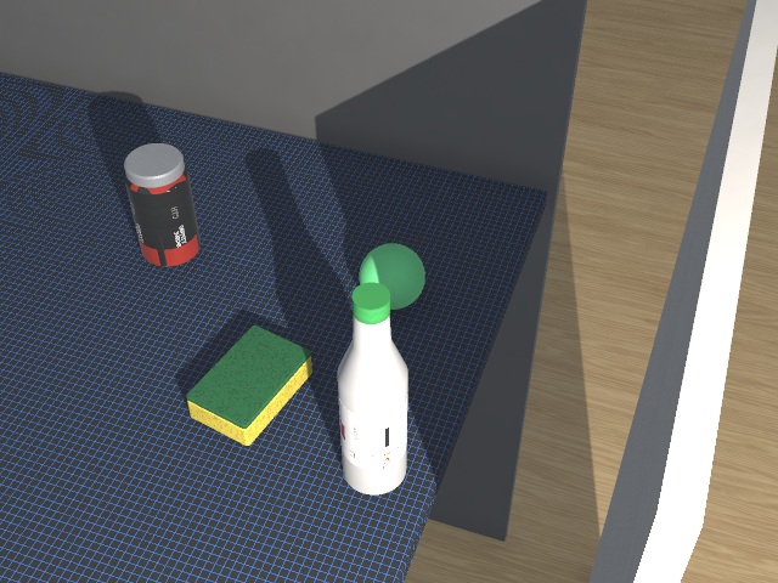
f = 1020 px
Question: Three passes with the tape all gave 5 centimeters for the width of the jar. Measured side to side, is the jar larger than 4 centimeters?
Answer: yes

